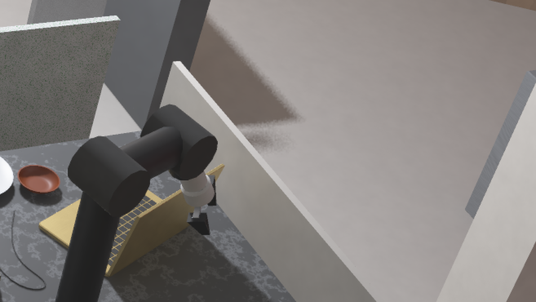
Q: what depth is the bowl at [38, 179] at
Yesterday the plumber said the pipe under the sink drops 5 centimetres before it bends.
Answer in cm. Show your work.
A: Physical size ≈ 9.7 cm
Opposite edges: (18, 172), (58, 185)
Apparent size = √((58 - 18)² + (185 - 172)²) = 42 px
Focal length ≈ 1650 px
Distance = focal length × physical size / apparent size = 1650 × 9.7 / 42 = 381.1 cm
